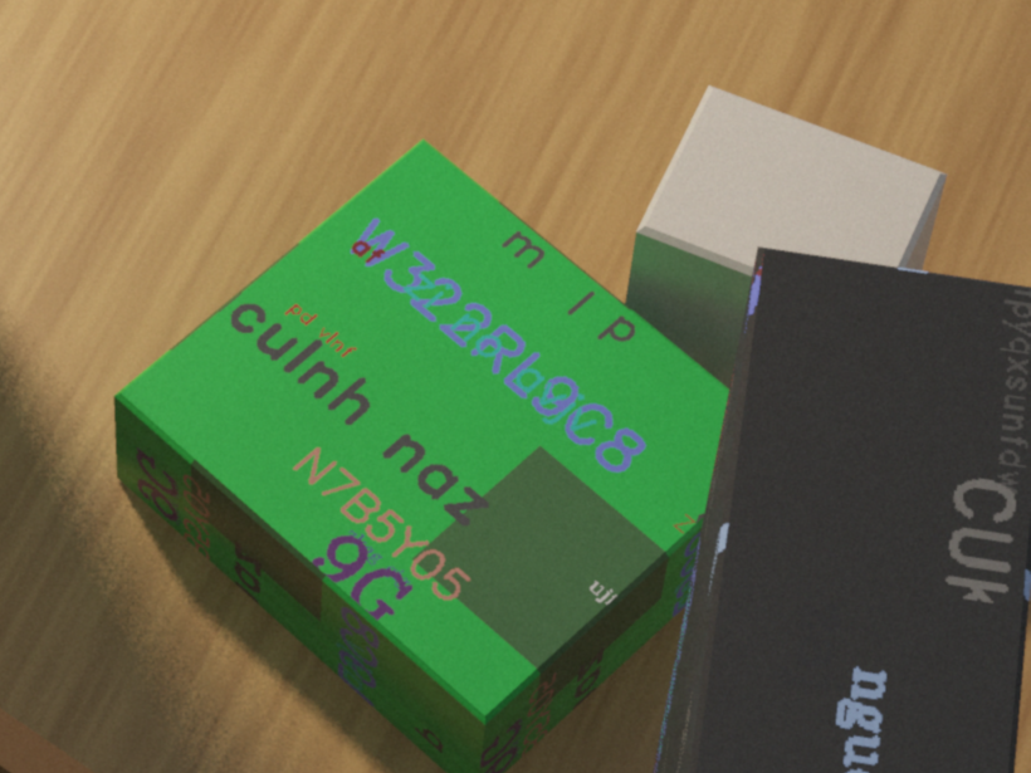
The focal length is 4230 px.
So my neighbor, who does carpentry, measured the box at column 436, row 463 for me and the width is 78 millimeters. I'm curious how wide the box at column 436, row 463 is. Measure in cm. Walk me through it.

Actual span ≈ 7.8 cm (as stated)
There's nothing to calculate: the width is 7.8 cm.
